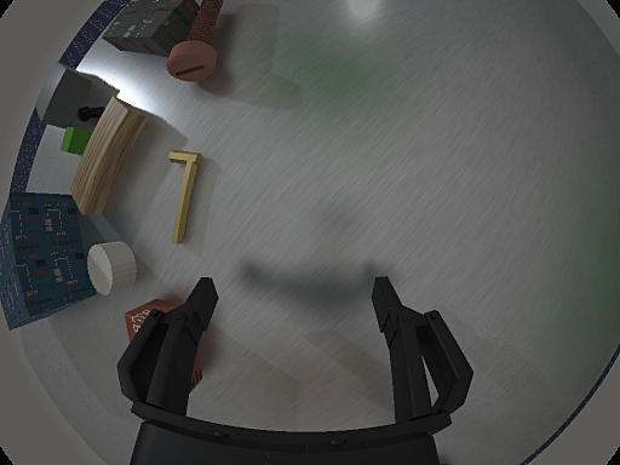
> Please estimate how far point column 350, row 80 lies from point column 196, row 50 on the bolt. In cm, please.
11.1 cm.
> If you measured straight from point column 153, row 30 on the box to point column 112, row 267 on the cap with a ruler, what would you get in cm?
19.9 cm.
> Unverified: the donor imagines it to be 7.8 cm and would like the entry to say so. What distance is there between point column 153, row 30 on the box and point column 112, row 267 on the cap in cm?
19.9 cm.
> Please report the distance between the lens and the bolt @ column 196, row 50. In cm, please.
11.4 cm.
